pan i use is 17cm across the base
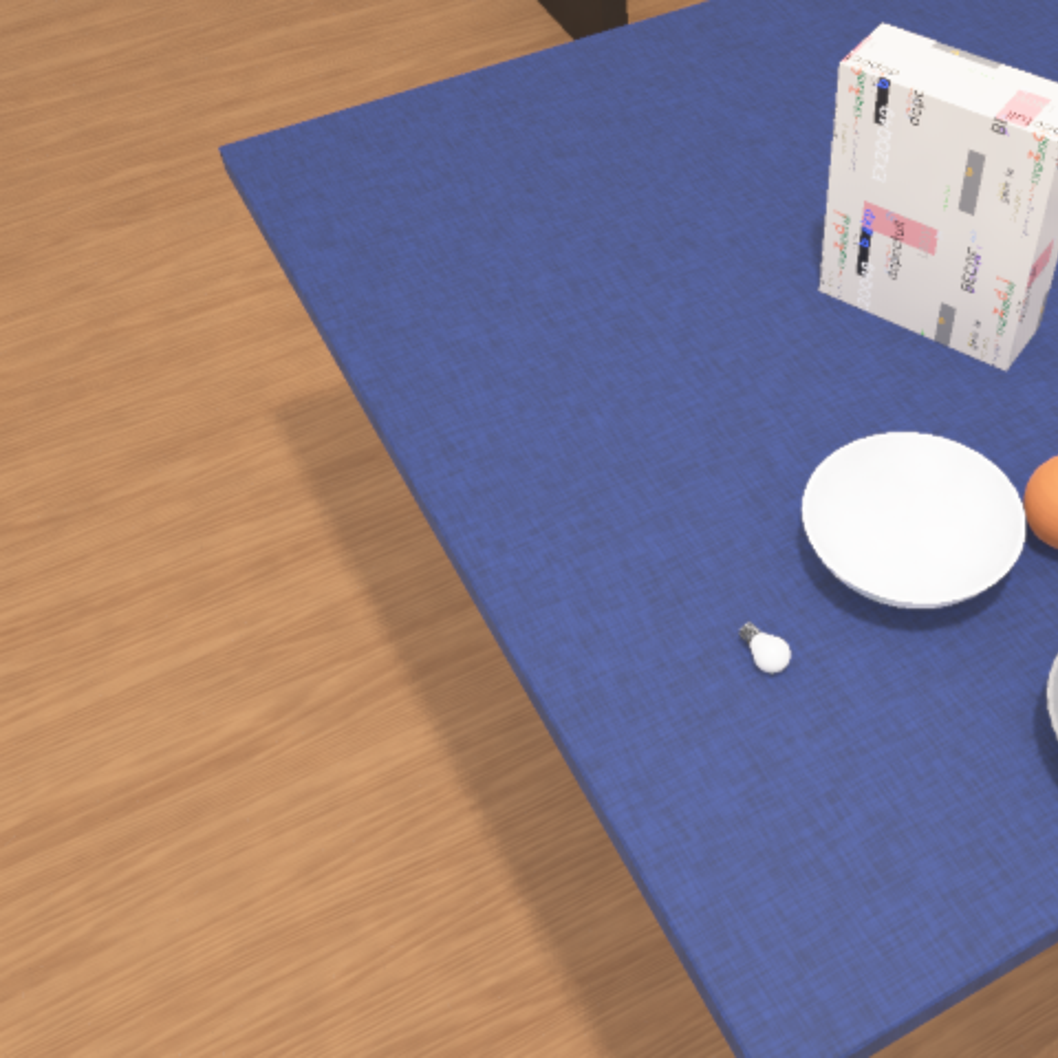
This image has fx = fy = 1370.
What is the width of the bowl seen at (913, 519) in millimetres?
roughly 145mm
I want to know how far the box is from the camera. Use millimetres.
roughly 967mm
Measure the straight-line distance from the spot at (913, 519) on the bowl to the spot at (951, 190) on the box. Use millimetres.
roughly 235mm
